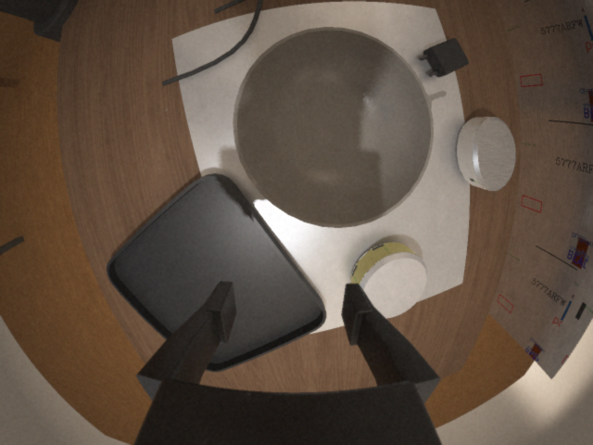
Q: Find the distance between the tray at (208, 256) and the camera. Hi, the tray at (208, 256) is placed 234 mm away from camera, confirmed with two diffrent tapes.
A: 234 mm.
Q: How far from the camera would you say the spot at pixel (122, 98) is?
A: Depth: 176 mm.
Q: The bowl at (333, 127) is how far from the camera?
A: That's 202 mm.
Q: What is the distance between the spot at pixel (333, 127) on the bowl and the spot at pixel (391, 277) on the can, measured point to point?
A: It comes to 156 mm.
